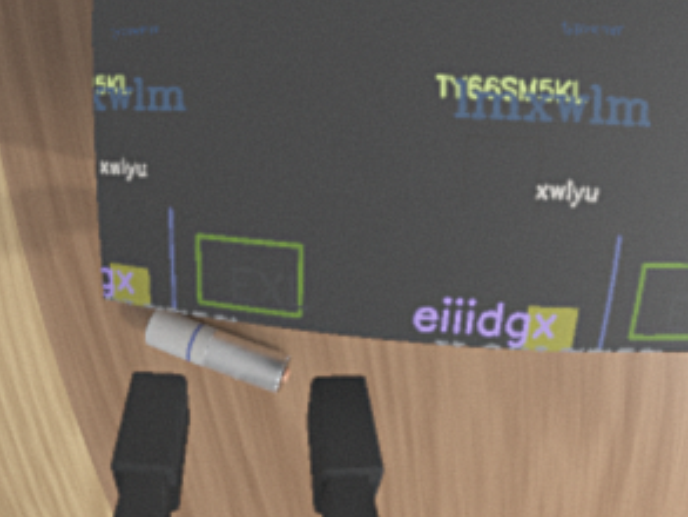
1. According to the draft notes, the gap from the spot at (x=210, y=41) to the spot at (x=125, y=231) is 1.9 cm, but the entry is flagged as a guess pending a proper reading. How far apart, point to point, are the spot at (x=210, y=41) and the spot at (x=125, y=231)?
Looks like 3.4 cm.
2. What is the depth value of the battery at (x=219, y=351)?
The battery at (x=219, y=351) sits about 18.6 cm away.
